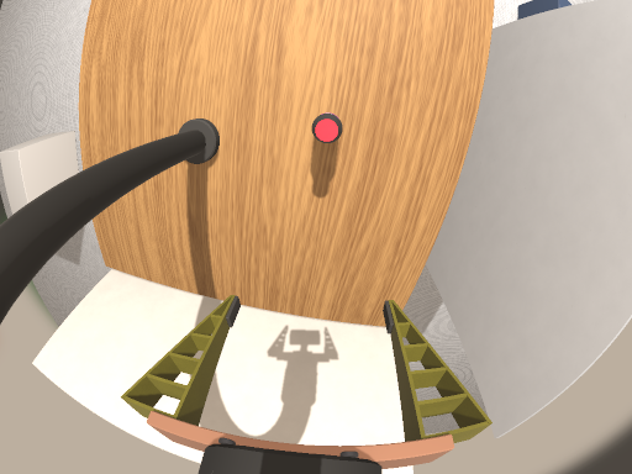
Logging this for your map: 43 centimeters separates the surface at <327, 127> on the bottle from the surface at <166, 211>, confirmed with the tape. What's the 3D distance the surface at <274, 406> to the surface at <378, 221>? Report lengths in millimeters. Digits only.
448
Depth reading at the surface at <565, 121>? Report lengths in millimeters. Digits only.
310
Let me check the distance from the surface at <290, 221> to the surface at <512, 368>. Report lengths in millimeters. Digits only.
616
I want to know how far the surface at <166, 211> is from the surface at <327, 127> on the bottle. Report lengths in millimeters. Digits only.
430
